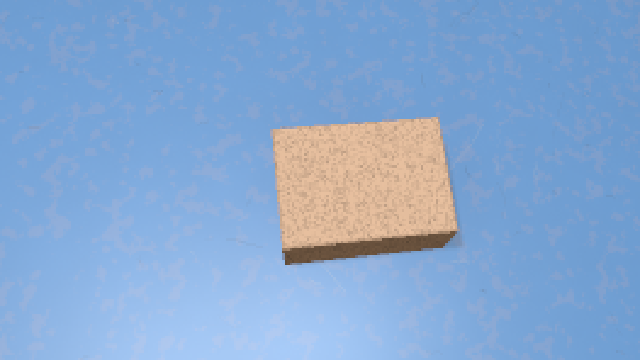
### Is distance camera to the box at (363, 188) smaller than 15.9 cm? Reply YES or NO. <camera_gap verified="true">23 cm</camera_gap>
NO

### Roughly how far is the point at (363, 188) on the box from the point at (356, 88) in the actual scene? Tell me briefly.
6.3 cm

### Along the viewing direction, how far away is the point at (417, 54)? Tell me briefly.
28.3 cm.

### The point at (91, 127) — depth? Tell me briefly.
It's 26.8 cm away.

